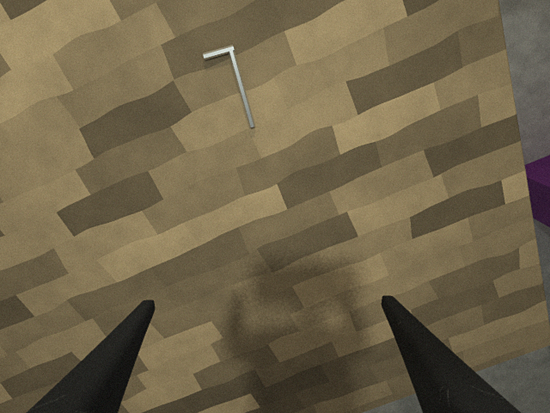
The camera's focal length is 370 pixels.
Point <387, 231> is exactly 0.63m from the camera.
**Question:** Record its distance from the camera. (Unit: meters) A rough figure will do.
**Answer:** 0.63

